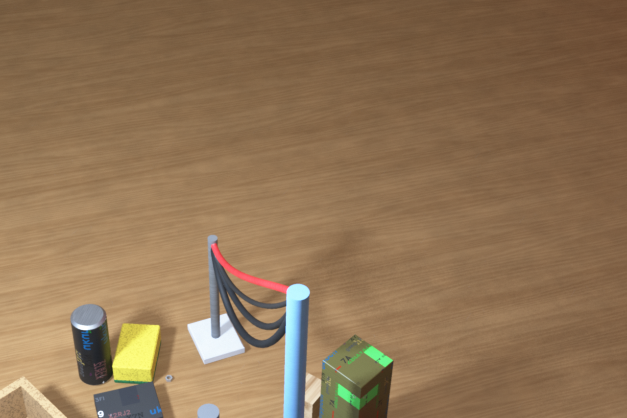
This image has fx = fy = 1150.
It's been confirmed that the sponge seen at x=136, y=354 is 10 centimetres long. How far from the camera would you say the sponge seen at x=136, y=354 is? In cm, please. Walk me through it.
Actual size: about 10.0 cm, as given
Edge pixels: (130, 383), (142, 324)
Size in the image = sqrt((142 - 130)^2 + (383 - 324)^2) = 60 px
Distance = focal length * actual size / size in the image = 1150 * 10.0 / 60 = 191.7 cm
